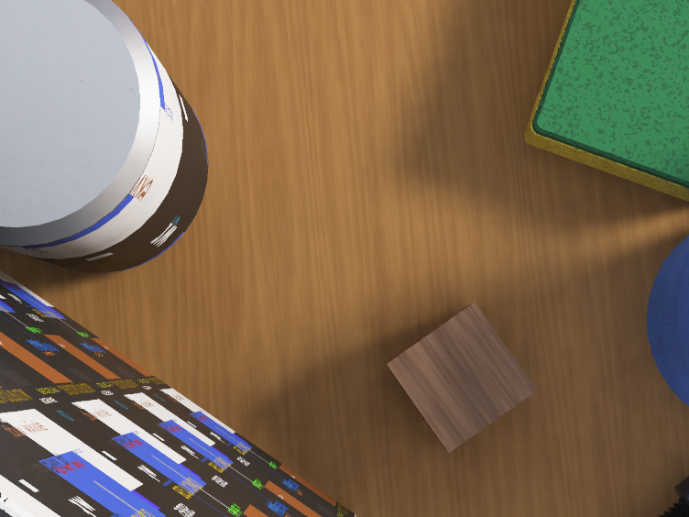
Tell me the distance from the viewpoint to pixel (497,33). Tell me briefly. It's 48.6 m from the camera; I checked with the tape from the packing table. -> It looks closer to 48.6 centimeters, so I'd double-check that 48.6 m.
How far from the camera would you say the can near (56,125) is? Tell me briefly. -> Approximately 36.3 centimeters.
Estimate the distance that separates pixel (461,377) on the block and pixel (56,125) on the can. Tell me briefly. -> I'd say 14.7 centimeters.
